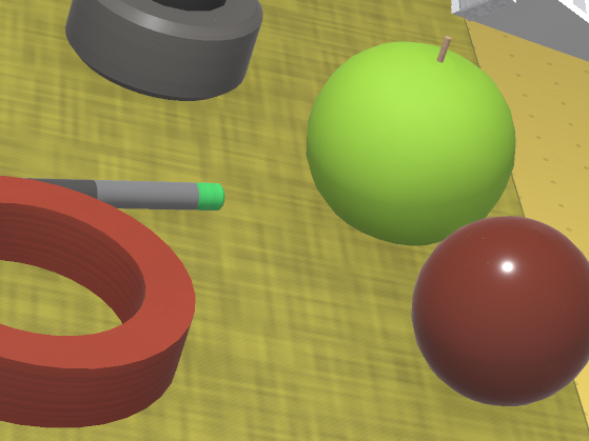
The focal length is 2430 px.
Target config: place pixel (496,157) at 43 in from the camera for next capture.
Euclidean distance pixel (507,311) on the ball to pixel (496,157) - 4 in
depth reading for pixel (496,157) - 35.5 in
